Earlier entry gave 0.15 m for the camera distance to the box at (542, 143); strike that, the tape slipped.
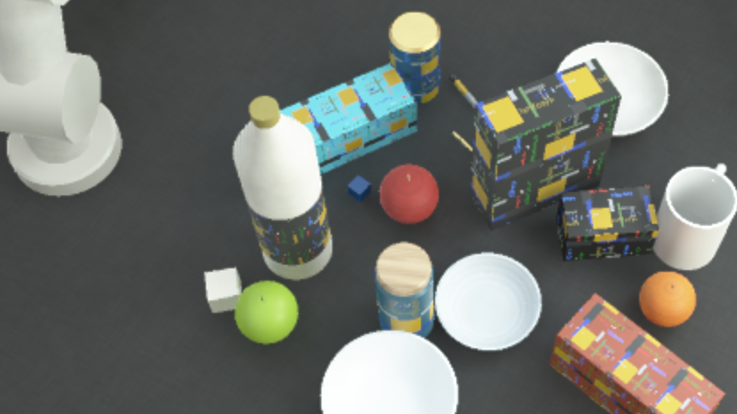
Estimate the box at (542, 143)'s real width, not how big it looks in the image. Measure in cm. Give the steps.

Depth ≈ 131.4 cm
Opposite edges: (472, 171), (617, 113)
Span in the image = √((617 − 472)² + (171 − 113)²) = 156 px
Focal length ≈ 1100 px
Physical span = depth × span in the image ÷ focal length = 131.4 × 156 ÷ 1100 = 18.6 cm
